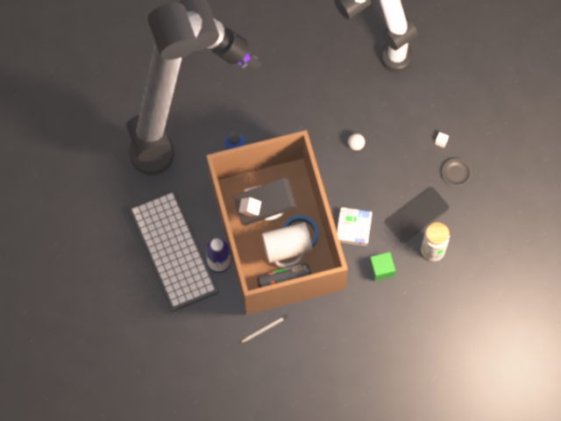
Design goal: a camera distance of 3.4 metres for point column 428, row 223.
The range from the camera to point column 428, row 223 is 4.5 metres.
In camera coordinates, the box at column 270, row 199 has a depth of 4.3 metres.
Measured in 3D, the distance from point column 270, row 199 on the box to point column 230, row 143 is 0.2 metres.
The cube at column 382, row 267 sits 4.4 metres from the camera.
